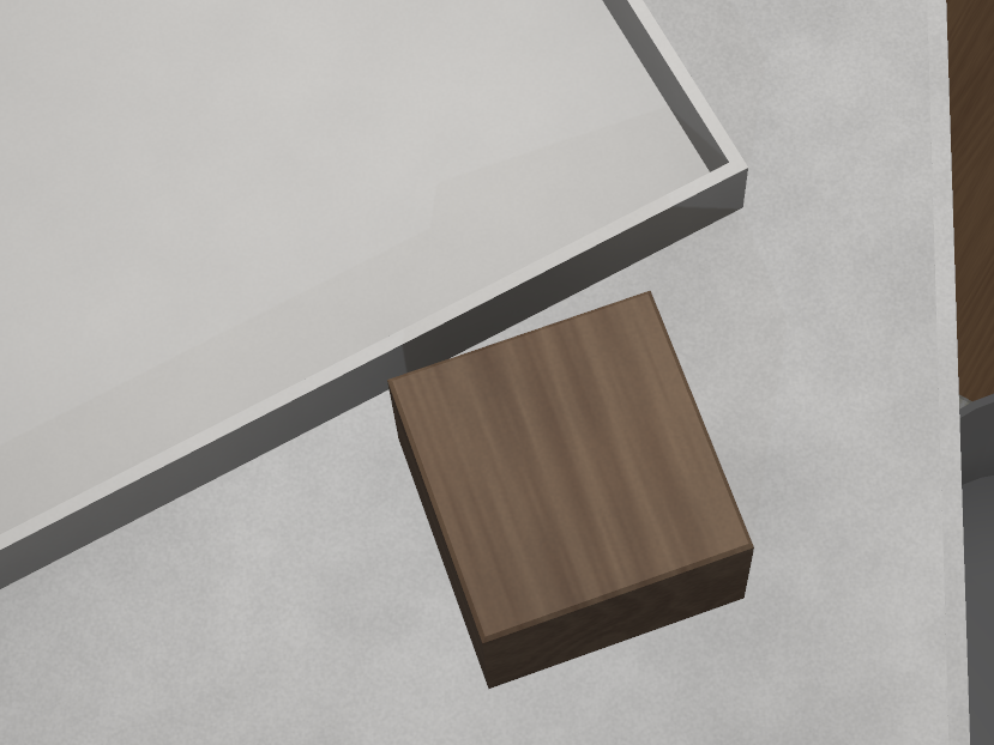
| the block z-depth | 512 millimeters. |
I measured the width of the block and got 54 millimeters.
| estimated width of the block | 54 millimeters. |
